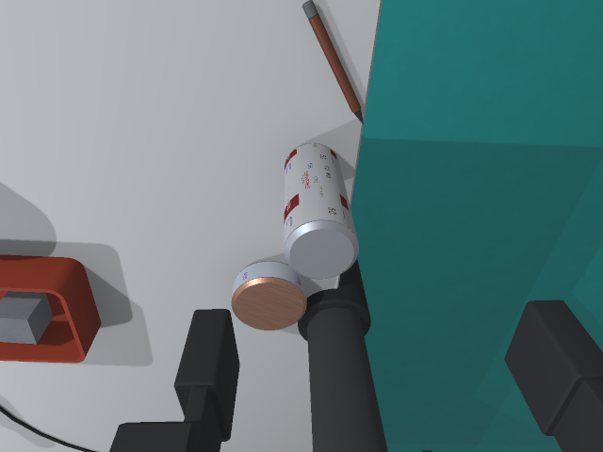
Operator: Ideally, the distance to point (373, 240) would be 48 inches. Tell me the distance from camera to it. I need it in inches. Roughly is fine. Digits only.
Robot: 62
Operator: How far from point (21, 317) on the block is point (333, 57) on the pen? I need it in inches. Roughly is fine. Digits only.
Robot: 17
